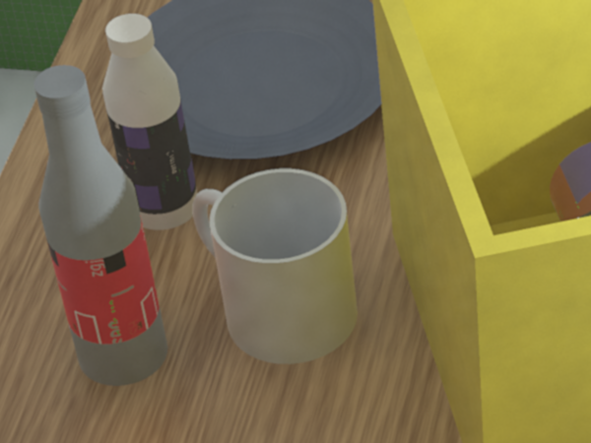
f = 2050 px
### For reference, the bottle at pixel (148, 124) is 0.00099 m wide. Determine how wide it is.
It looks closer to 0.05 m, so I'd double-check that 0.00099 m.

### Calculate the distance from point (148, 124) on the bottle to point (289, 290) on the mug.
0.17 m

